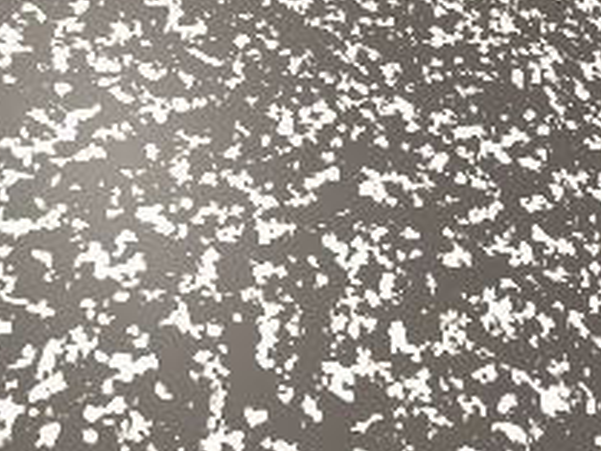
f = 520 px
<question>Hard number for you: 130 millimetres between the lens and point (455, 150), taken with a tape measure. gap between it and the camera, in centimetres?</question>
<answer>13 centimetres</answer>
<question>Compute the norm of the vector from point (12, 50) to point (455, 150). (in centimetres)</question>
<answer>Approximately 9.9 centimetres</answer>
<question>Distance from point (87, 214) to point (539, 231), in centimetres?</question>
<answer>Approximately 9.8 centimetres</answer>
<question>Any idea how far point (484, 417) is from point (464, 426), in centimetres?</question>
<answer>Approximately 0.5 centimetres</answer>
